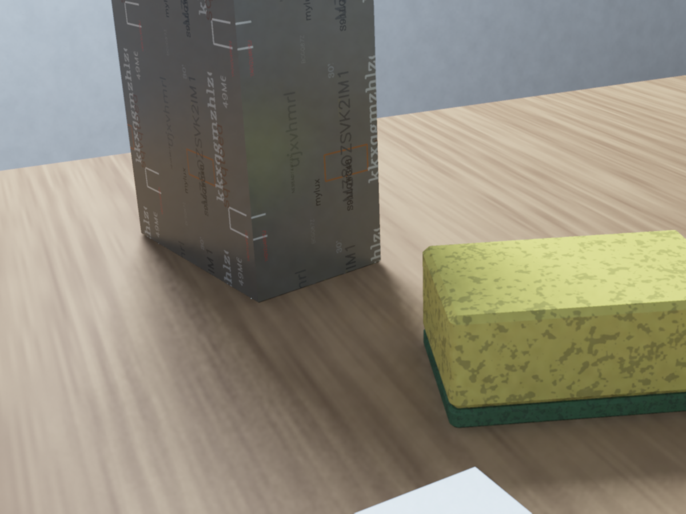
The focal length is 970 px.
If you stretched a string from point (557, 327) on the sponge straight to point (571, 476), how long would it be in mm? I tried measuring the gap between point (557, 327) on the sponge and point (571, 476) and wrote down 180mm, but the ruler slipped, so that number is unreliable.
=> 40mm
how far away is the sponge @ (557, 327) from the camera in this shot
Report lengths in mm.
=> 267mm
